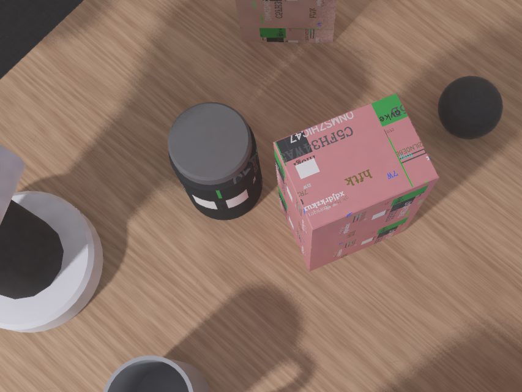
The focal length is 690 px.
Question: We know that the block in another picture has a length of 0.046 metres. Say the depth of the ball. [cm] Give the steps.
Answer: Actual size ~ 5.5 cm
Edges: (437, 107), (502, 107)
Size in the image = 502 - 437 = 65 px
Distance from the camera = focal length * actual size / size in the image = 690 * 5.5 / 65 = 58.4 cm
